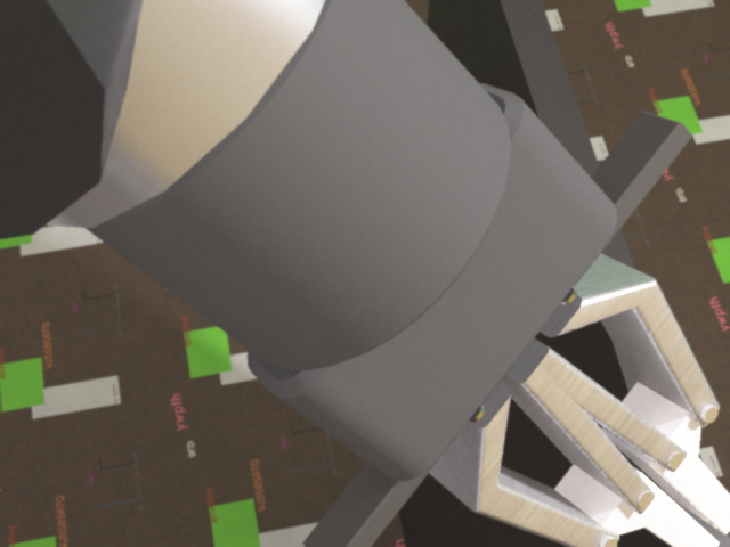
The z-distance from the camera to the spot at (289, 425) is 164.2 cm.
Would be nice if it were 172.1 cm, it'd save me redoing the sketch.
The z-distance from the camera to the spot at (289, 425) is 164.2 cm.
